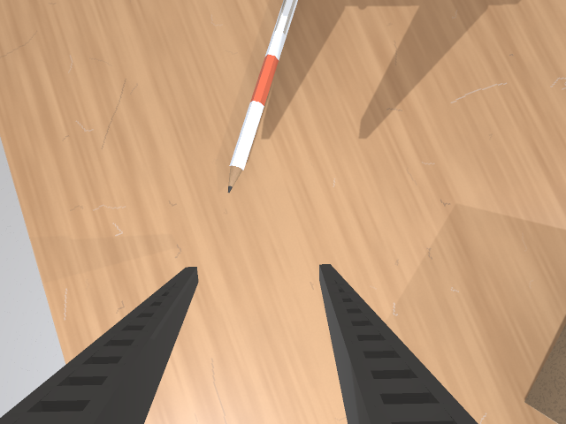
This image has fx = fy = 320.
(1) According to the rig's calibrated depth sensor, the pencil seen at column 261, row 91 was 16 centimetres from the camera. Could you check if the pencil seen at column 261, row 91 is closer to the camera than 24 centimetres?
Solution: yes
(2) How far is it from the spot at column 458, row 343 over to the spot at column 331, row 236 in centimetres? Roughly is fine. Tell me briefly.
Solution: 8 centimetres
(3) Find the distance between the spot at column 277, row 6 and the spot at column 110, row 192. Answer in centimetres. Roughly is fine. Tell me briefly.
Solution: I get 13 centimetres.
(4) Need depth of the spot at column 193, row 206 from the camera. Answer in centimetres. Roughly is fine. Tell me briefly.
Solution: It's 16 centimetres away.
